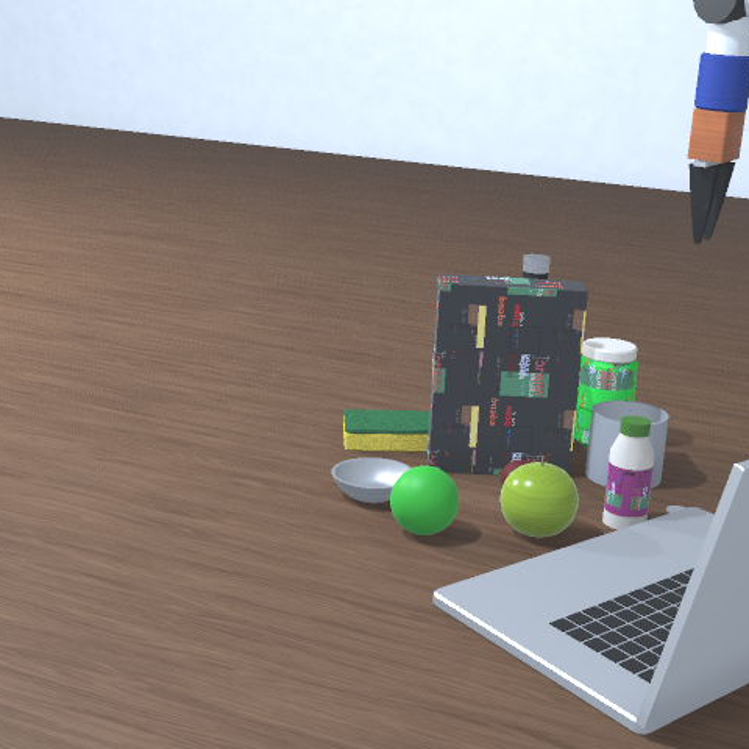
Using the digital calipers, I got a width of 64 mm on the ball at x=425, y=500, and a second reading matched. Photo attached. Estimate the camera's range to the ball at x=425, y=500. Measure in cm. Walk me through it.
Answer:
True size ≈ 6.4 cm, as given
Edge pixels: (390, 500), (457, 500)
Apparent size = 457 − 390 = 67 px
Focal length ≈ 1150 px
Depth = focal length × true size / apparent size = 1150 × 6.4 / 67 = 109.9 cm
